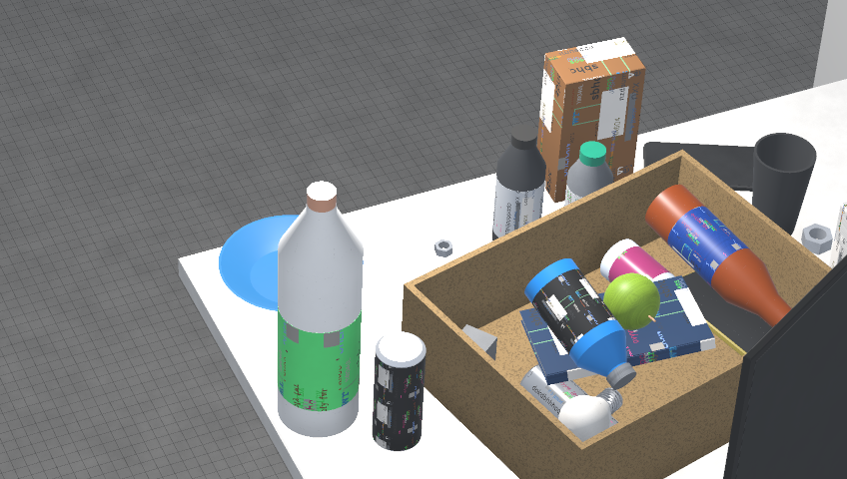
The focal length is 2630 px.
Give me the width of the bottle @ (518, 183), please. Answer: 0.05 m
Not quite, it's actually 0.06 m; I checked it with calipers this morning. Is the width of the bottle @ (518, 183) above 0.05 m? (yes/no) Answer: yes
